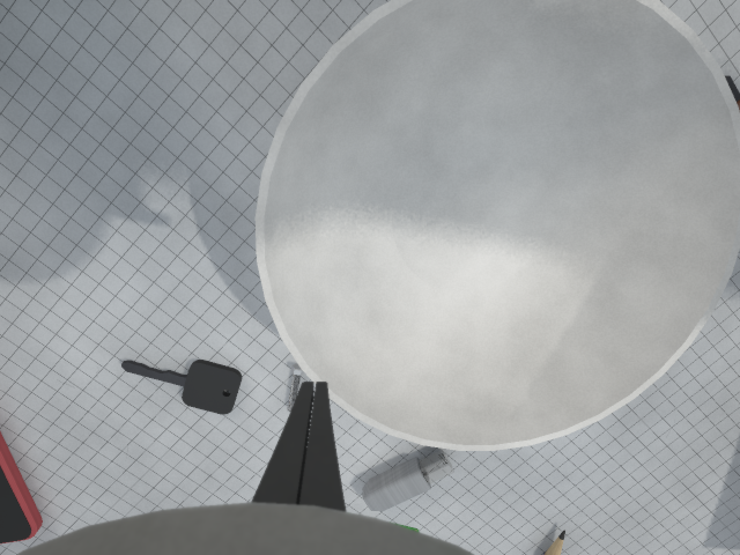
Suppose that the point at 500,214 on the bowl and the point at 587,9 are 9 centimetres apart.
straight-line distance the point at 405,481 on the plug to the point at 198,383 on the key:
12.6 centimetres
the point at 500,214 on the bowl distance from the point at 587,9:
9 centimetres
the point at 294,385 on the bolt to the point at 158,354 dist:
7.2 centimetres
